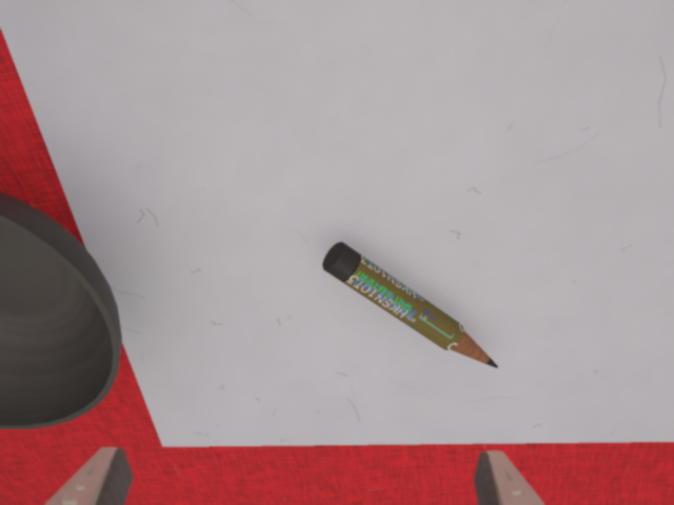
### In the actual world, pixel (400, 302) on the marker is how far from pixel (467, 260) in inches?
around 1.5 inches

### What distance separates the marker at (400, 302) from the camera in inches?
around 10.3 inches

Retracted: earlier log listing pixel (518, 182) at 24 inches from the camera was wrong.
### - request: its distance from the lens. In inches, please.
around 9.4 inches

